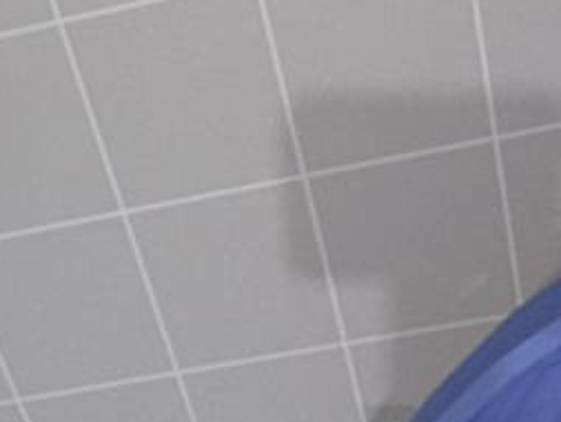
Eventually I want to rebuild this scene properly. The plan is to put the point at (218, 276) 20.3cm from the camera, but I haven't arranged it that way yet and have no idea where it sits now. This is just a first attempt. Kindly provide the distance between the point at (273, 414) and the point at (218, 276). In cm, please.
approx. 3.4cm

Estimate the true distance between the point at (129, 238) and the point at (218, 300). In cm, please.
approx. 2.2cm

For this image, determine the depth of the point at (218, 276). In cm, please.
approx. 17.6cm

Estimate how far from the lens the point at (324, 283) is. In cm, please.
approx. 17.4cm

